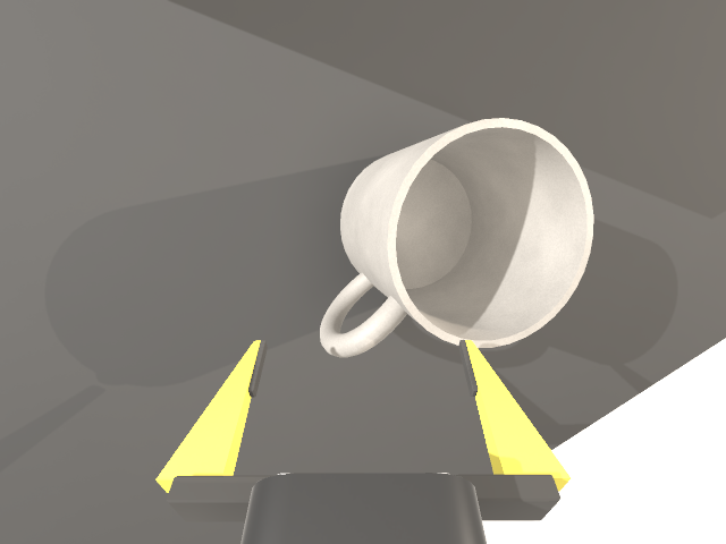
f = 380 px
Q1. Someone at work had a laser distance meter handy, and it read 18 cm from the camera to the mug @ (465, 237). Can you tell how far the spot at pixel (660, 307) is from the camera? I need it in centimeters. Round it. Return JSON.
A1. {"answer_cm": 22}

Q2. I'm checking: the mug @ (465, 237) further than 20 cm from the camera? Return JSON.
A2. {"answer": false}

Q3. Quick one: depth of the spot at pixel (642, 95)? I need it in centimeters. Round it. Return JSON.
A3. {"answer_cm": 19}

